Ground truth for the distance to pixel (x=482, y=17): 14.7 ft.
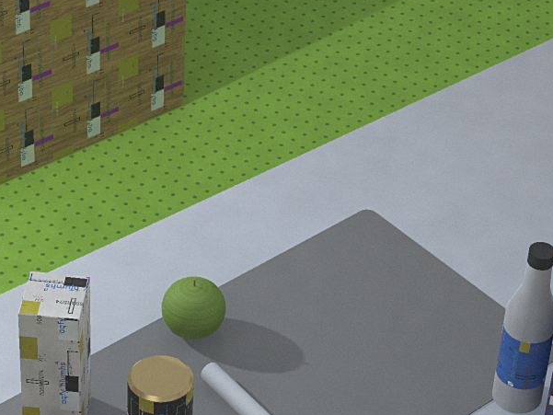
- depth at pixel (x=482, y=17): 14.7 ft
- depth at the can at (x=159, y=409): 7.6 ft
